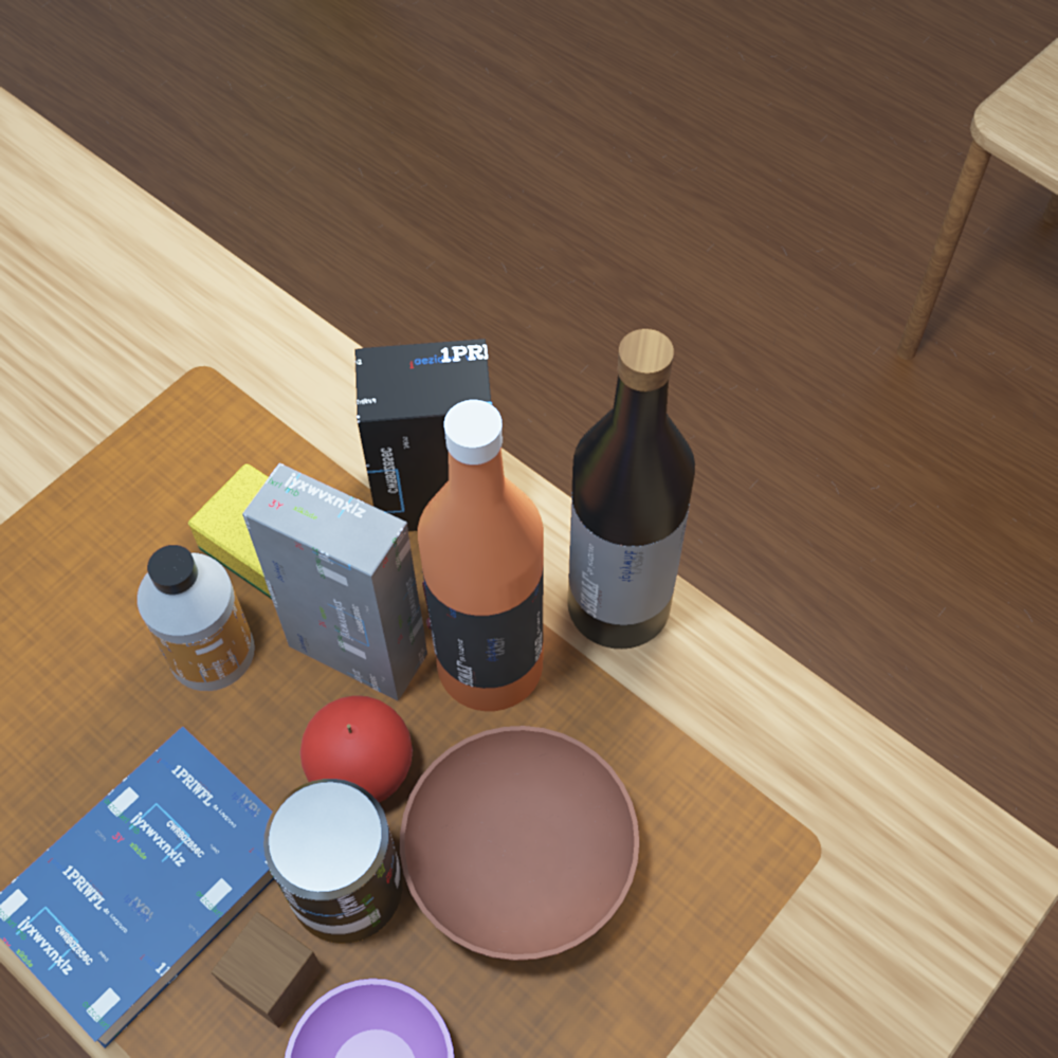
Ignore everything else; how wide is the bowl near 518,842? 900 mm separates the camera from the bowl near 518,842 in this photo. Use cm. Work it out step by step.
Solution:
Depth = 90.0 cm (given)
Opposite edges: (435, 926), (602, 758)
Span in the image = √((602 - 435)² + (926 - 758)²) = 237 px
Focal length ≈ 1400 px
Actual span = depth · span in the image / focal length = 90.0 · 237 / 1400 = 15.2 cm
